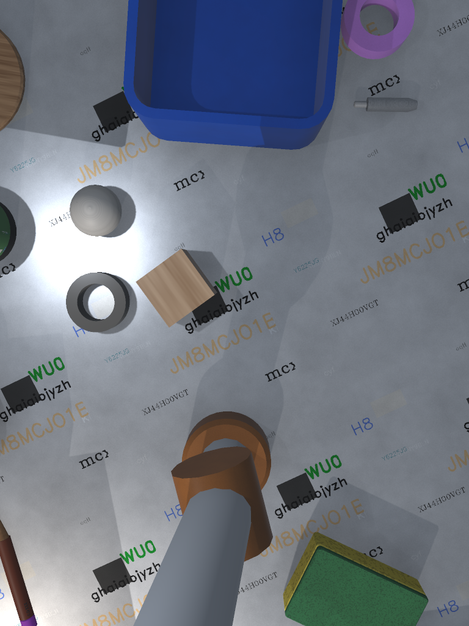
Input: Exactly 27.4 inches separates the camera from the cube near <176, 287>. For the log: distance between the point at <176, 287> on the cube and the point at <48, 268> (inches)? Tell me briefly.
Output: It comes to 6.8 inches.
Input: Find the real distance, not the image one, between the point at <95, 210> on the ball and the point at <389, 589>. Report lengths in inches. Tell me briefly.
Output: Straight line: 21.5 inches.
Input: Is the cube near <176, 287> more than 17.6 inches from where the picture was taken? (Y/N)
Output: Y
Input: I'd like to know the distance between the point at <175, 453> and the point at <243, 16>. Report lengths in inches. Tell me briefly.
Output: Straight line: 20.5 inches.
